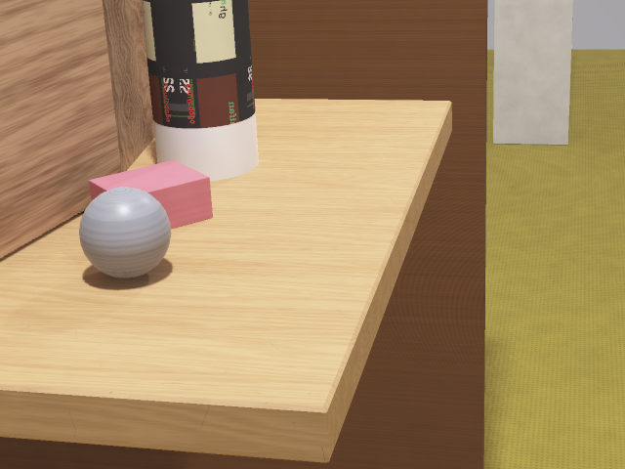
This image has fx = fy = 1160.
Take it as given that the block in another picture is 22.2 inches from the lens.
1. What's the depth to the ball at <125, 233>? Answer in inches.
25.6 inches
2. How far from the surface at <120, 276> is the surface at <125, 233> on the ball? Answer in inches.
1.2 inches
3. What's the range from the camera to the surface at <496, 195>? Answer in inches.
135 inches
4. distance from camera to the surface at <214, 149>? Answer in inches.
32.8 inches
